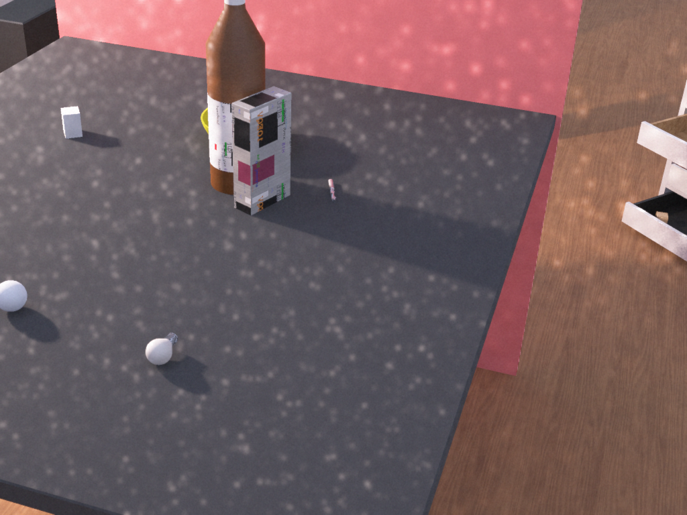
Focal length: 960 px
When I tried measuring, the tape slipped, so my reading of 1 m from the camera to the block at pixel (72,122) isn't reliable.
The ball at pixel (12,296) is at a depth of 1.2 m.
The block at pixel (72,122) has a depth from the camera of 1.7 m.
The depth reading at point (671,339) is 2.3 m.
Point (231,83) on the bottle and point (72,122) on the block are 0.4 m apart.
